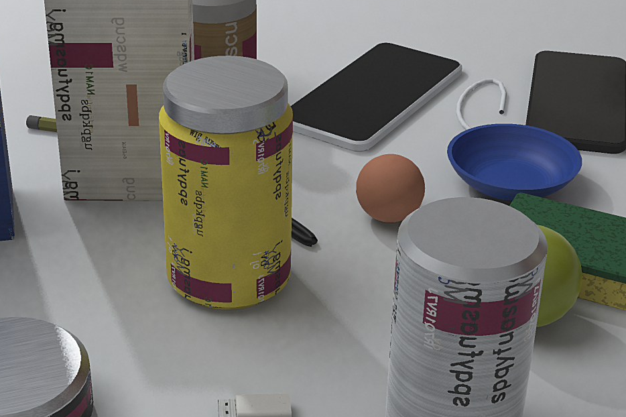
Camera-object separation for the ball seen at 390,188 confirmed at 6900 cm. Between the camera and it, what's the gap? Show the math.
6900 cm can't be right, so I'll go by the picture.
Actual size: about 4.2 cm
Edge pixels: (356, 188), (424, 188)
Size in the image = 424 - 356 = 68 px
Focal length: about 1260 px
Depth = focal length * actual size / size in the image = 1260 * 4.2 / 68 = 77.8 cm
